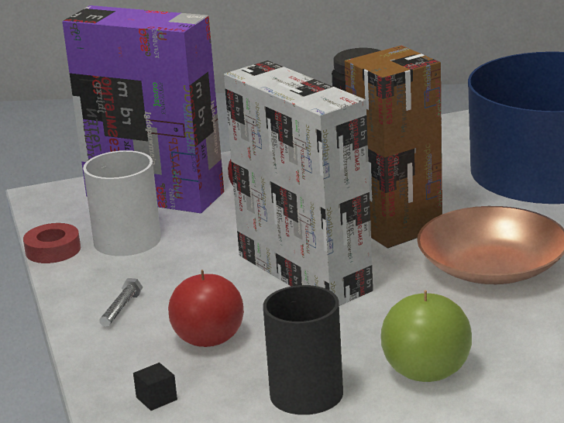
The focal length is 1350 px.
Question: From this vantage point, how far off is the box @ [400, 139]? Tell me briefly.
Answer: About 142.8 cm from the camera.

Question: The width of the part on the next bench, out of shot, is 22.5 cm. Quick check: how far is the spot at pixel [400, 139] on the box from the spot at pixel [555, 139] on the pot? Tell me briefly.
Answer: Estimated: 19.8 cm.

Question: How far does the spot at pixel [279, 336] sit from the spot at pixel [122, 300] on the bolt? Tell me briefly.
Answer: approx 26.3 cm

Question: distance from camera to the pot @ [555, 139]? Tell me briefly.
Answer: Its depth is about 150.9 cm.

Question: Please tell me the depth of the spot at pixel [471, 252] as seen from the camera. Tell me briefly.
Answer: Estimated at 144.5 cm.

